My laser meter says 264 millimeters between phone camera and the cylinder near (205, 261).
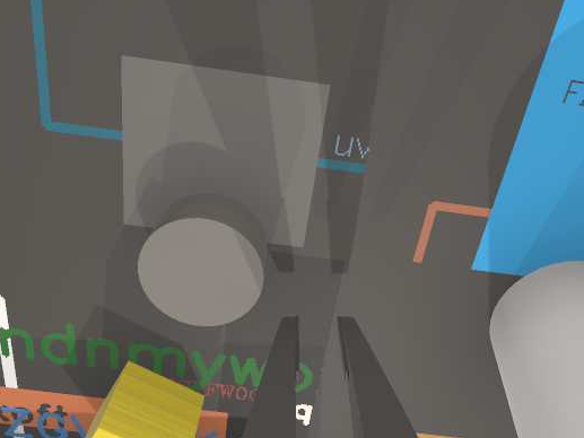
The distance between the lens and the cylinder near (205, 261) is 264 millimeters.
